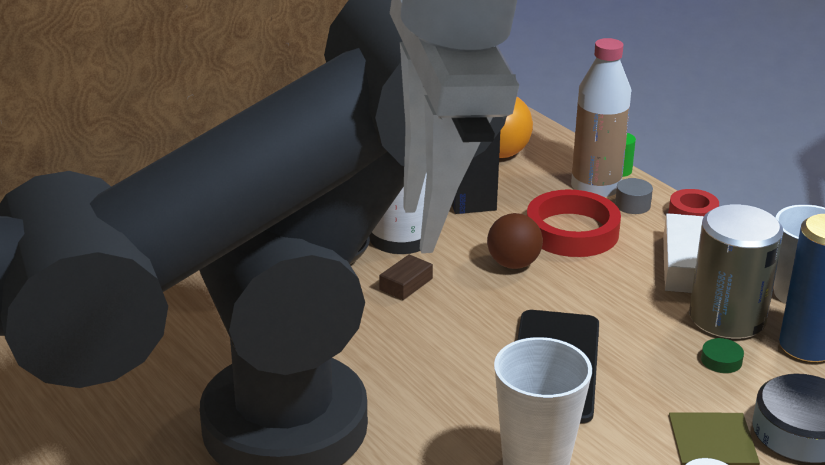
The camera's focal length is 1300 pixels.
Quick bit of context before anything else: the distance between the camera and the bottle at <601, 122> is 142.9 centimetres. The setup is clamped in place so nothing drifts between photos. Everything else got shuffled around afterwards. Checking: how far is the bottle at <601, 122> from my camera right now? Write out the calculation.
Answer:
Depth = 142.9 cm (given)
So the depth is 142.9 cm.
